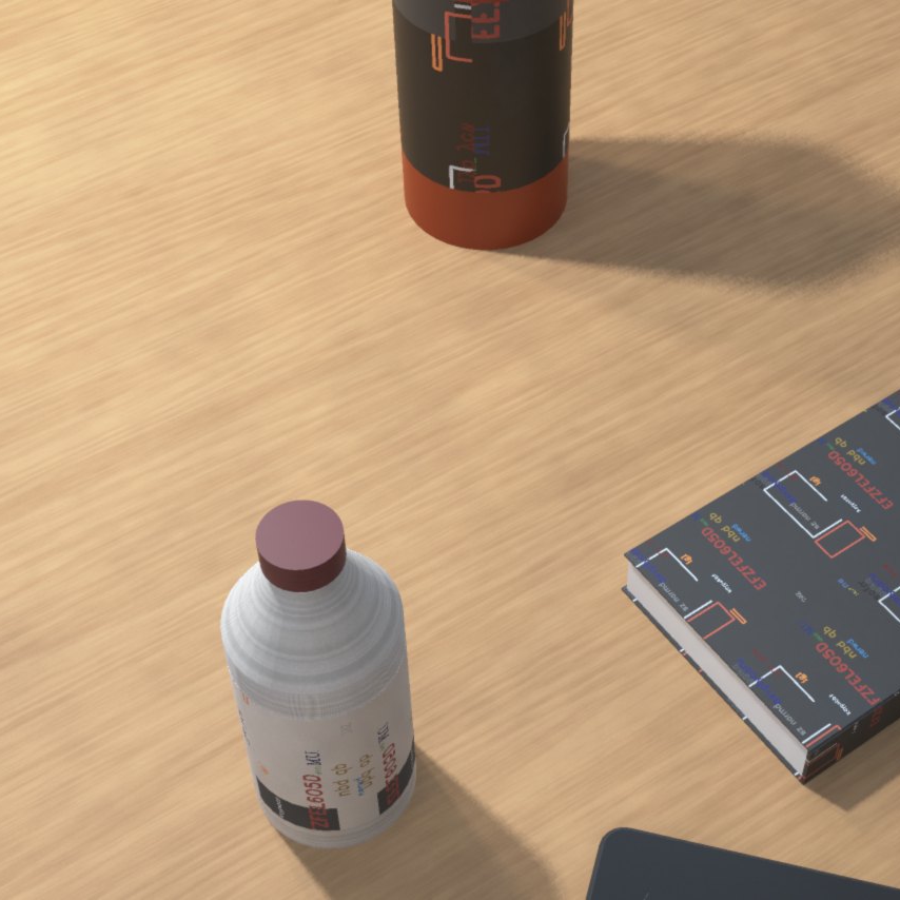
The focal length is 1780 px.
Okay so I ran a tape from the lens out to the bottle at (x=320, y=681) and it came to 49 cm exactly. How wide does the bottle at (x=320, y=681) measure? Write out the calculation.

Distance from the camera = 49.0 cm (your figure)
Endpoints: (234, 692), (406, 655)
Size in the image = √((406 - 234)² + (692 - 655)²) = 176 px
True size = distance from the camera · size in the image / focal length = 49.0 · 176 / 1780 = 4.8 cm
